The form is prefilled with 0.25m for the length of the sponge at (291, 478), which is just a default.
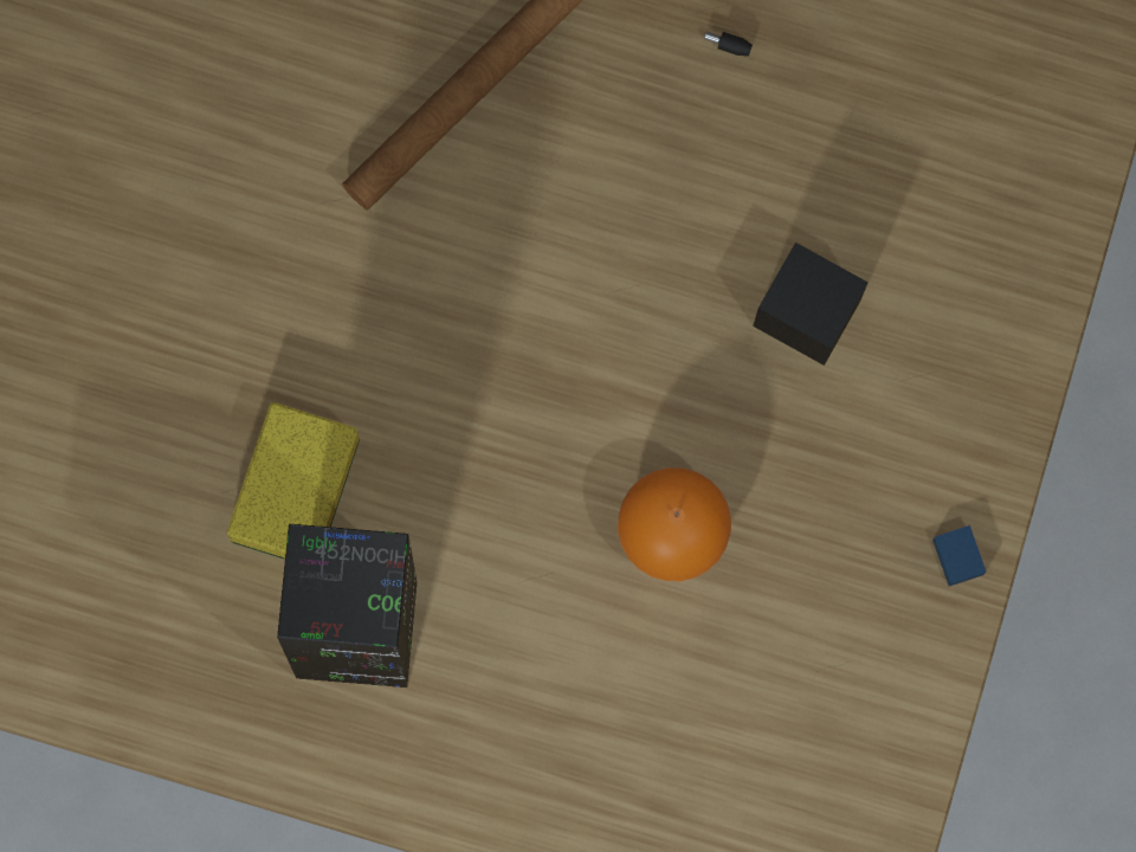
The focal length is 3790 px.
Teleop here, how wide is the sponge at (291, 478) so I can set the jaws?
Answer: Approximately 0.06m.
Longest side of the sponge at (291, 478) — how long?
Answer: I'd put the sponge at (291, 478) at 0.09m.
